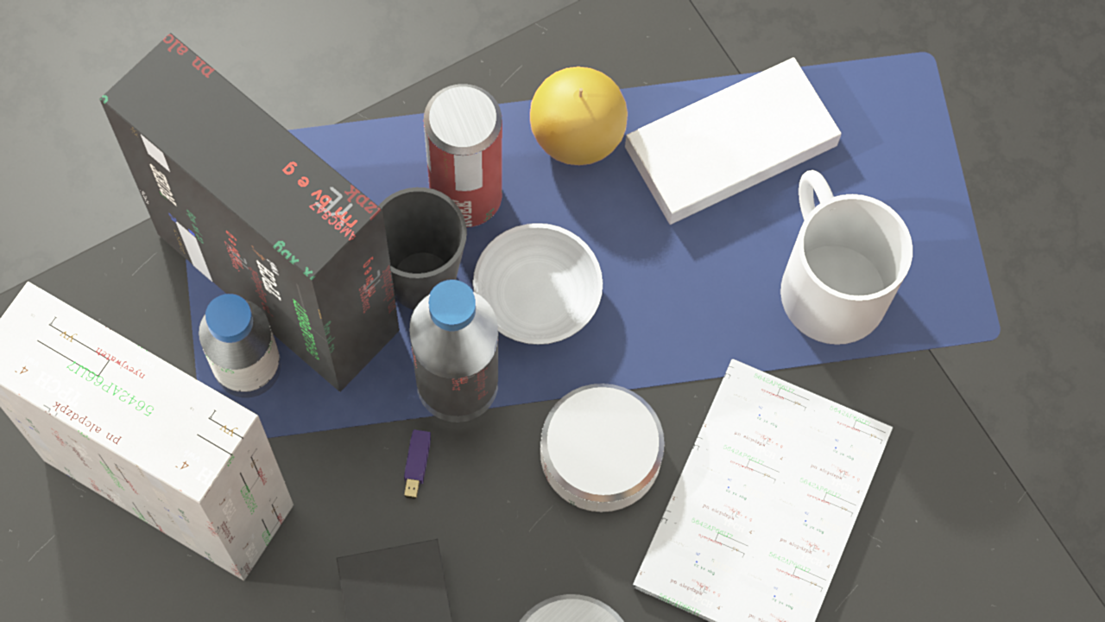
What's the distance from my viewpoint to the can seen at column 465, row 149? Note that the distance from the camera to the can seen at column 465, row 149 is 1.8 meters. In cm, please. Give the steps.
Distance from the camera = 180.0 cm (your figure)
There's nothing to calculate: the depth is 180.0 cm.
